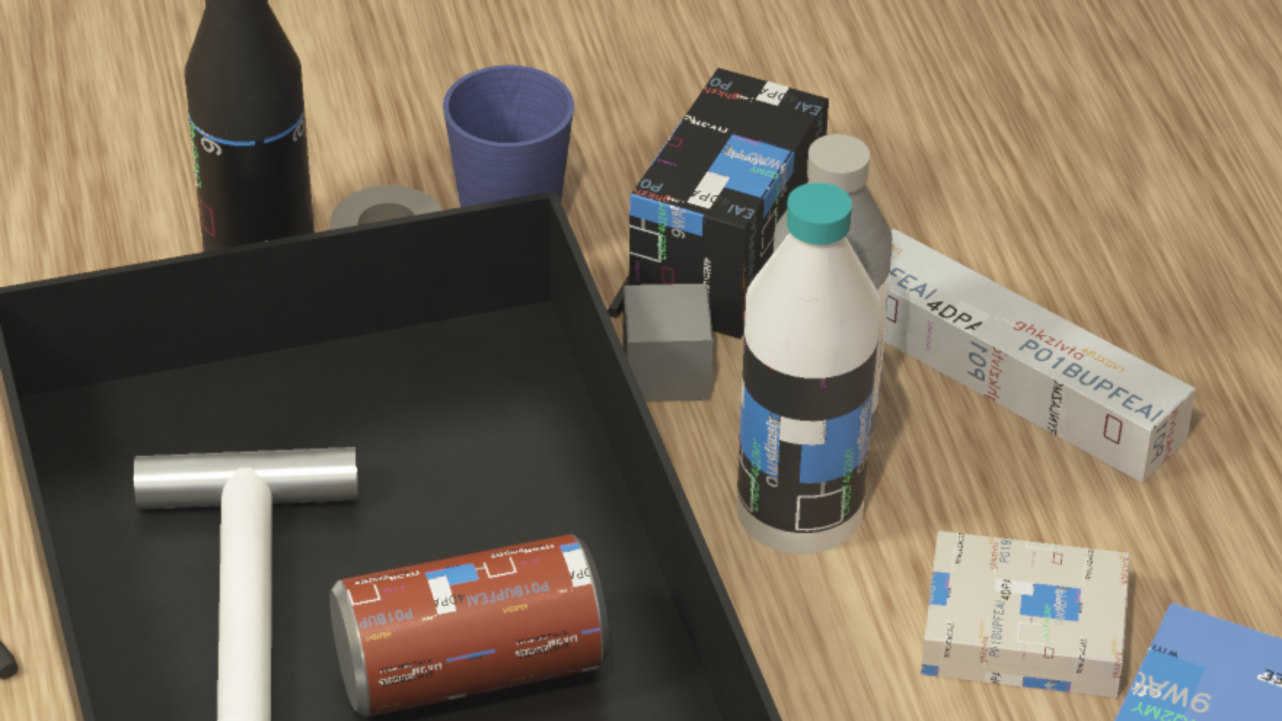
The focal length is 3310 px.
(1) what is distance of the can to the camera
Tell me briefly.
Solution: Roughly 1.54 metres.
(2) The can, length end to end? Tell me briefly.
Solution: About 0.13 metres, I think.
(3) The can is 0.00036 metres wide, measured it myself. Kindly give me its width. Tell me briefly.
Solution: It looks closer to 0.07 metres, so I'd double-check that 0.00036 metres.
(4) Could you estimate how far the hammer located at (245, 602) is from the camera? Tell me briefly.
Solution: I'd say 1.59 metres.
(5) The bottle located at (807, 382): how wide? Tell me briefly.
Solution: Just about 0.06 metres.
